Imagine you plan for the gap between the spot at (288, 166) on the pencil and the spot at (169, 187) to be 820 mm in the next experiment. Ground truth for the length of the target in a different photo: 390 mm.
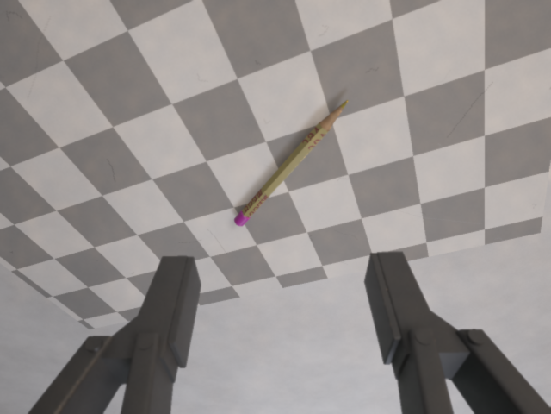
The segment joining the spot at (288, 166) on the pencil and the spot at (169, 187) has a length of 76 mm.
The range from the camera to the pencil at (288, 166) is 194 mm.
